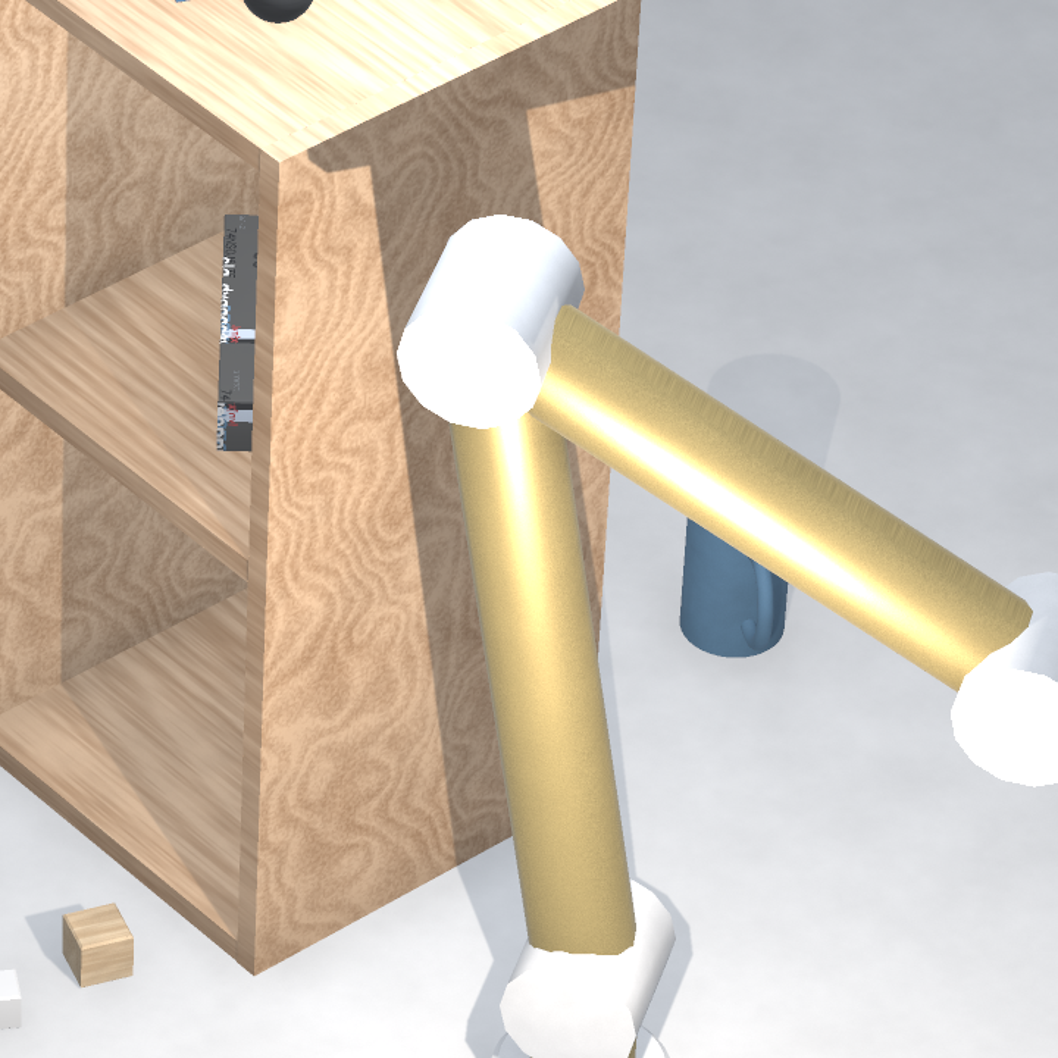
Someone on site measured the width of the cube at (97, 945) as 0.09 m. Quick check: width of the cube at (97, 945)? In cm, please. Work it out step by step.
Physical size = 9.0 cm (as stated)
So the width is 9.0 cm.
